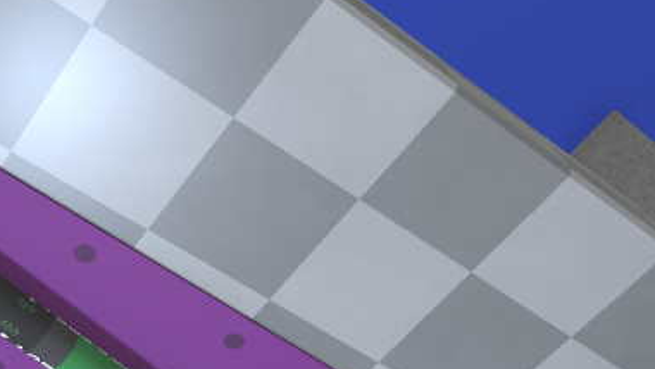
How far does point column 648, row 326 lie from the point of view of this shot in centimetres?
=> 24.6 cm
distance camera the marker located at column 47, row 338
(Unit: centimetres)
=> 21 cm
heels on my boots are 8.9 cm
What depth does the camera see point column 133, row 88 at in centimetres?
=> 18.7 cm
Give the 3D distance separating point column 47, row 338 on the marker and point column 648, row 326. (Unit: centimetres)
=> 19.7 cm
